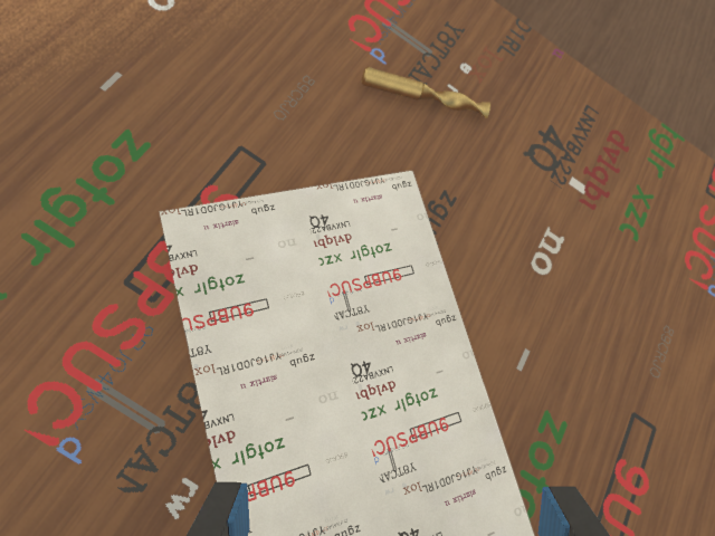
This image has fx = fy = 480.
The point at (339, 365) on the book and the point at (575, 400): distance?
Close to 0.17 m.

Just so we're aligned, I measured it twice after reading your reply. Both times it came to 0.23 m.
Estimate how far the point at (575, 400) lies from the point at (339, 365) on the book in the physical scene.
Straight line: 0.23 m.

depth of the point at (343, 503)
0.324 m from the camera.

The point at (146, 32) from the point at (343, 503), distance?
0.418 m

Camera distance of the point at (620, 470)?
That's 0.424 m.

